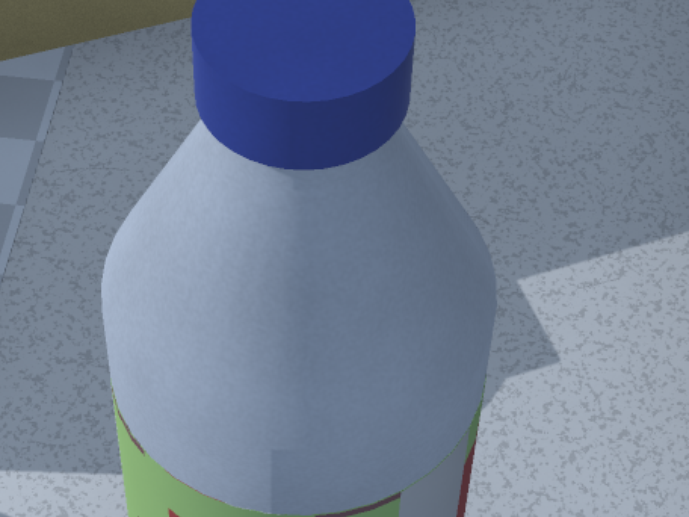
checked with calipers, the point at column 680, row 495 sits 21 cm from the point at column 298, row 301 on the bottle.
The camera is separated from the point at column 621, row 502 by 45.2 cm.
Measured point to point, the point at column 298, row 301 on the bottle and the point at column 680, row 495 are 21 cm apart.
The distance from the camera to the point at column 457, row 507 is 33.6 cm.
